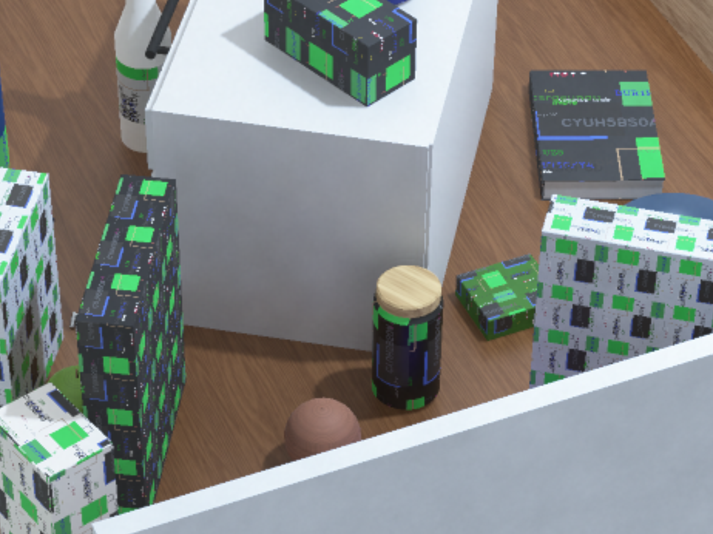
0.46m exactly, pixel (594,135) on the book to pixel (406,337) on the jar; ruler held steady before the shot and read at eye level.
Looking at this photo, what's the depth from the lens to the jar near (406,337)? It's 2.4m away.
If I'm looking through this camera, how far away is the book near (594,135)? That's 2.75m.
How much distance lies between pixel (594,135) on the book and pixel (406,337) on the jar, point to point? Straight line: 0.46m.
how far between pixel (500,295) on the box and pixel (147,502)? 0.45m
